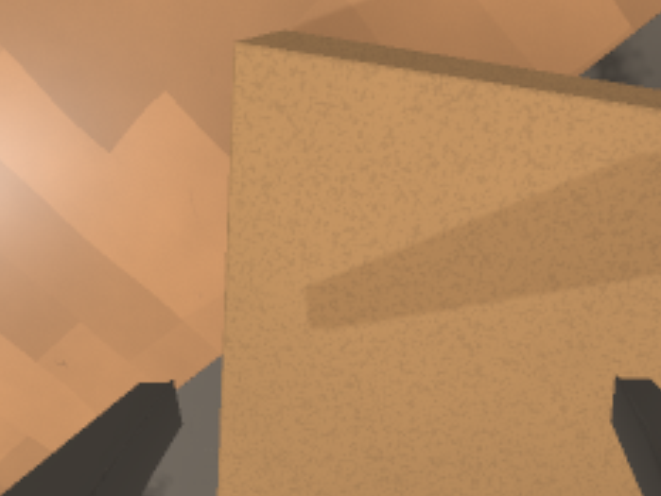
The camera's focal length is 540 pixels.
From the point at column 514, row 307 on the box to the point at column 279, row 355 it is 6.4cm.
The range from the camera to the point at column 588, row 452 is 15cm.
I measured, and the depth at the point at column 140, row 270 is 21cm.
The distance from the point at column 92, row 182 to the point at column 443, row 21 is 12.9cm.
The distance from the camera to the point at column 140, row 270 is 21cm.
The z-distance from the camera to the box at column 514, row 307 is 13.8cm.
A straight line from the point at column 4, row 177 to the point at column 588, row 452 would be 20.8cm long.
